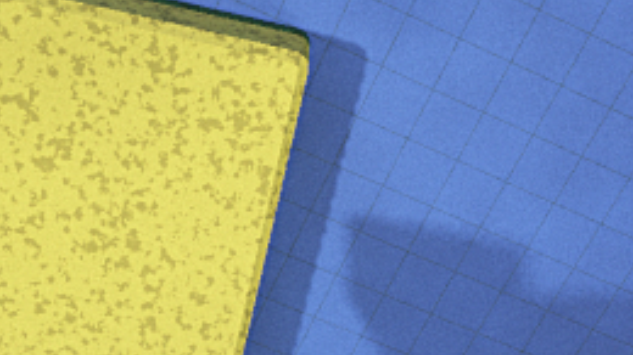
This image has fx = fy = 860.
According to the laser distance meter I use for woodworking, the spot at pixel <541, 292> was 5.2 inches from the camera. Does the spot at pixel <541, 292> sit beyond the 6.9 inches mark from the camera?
No
